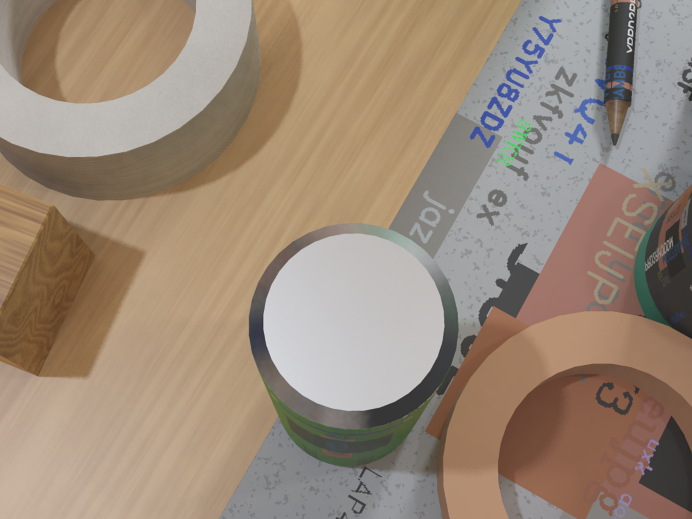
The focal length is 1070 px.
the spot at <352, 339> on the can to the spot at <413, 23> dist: 8.2 inches
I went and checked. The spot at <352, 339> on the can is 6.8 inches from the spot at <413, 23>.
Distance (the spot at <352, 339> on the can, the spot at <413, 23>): 6.8 inches
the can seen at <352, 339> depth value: 8.7 inches
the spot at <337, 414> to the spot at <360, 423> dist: 0.2 inches
